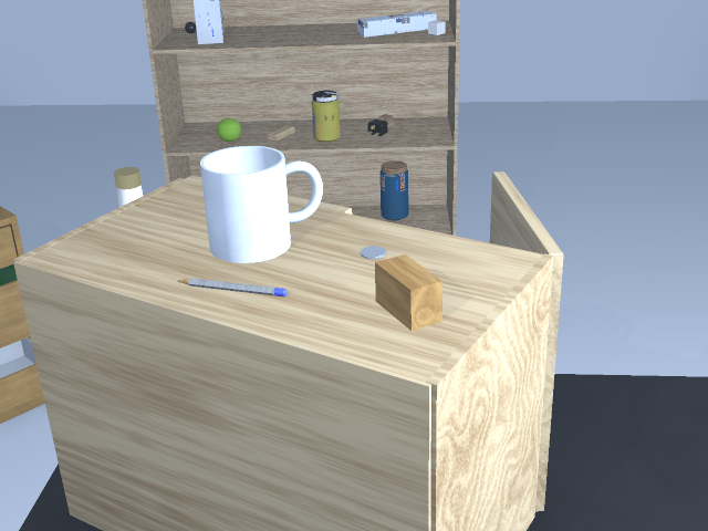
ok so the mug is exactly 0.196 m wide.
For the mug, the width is 0.196 m.
